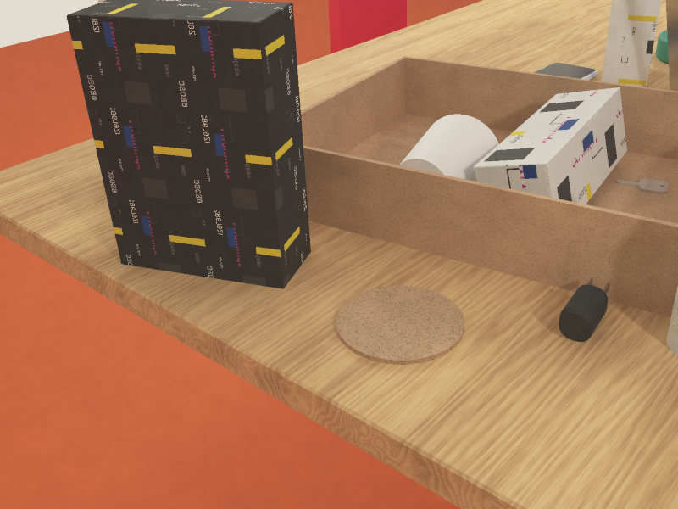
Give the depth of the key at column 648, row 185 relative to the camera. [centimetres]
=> 74.4
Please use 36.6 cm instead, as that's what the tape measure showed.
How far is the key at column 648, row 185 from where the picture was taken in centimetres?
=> 36.6
